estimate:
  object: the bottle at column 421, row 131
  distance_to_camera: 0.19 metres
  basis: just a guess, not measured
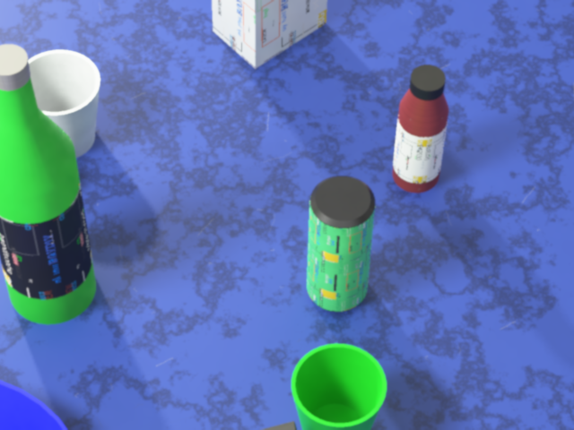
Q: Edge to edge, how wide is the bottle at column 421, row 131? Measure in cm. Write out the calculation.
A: Depth: about 138.1 cm
Edges: (398, 125), (445, 131)
Span in the image = sqrt((445 - 398)^2 + (131 - 125)^2) = 47 px
Focal length: about 1570 px
True span = depth * span in the image / focal length = 138.1 * 47 / 1570 = 4.1 cm
